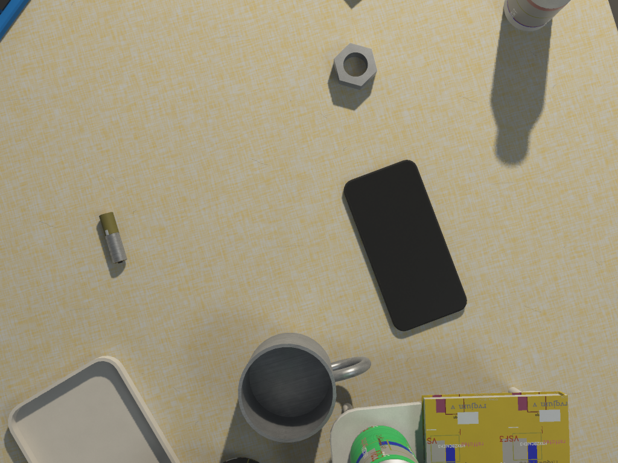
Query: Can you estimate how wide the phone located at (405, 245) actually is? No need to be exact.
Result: 8 cm
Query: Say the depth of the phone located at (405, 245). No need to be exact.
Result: 87 cm
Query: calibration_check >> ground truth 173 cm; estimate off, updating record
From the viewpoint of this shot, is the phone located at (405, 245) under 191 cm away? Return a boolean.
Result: True
